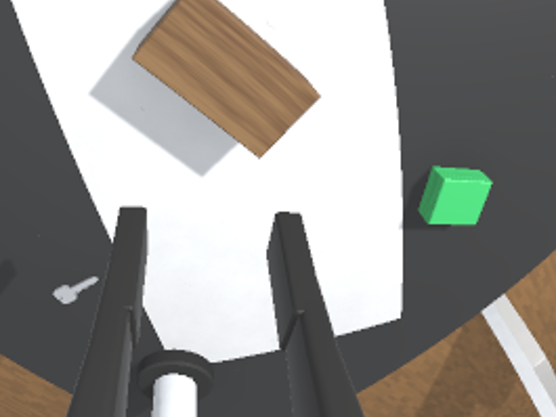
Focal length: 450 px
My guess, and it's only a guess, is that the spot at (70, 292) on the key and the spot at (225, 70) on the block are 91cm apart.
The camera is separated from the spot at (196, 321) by 45.6cm.
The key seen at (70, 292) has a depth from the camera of 40.8cm.
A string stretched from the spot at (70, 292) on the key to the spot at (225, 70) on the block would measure 27.9cm.
